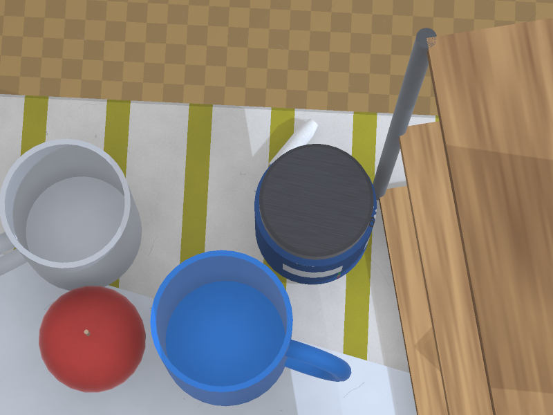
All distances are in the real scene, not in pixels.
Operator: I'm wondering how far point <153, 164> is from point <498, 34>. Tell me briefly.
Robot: roughly 39.2 centimetres
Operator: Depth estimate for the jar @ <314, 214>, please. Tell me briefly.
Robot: Its depth is about 104.6 centimetres.
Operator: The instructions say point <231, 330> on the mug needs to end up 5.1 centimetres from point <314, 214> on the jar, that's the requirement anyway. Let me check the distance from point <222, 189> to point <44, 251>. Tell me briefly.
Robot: About 11.1 centimetres apart.
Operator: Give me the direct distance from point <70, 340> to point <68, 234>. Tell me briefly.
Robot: I'd say 8.5 centimetres.
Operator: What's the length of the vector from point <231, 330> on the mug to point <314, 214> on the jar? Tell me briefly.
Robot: My estimate is 11.9 centimetres.
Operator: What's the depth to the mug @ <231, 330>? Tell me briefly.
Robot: Roughly 113.2 centimetres from the viewpoint.
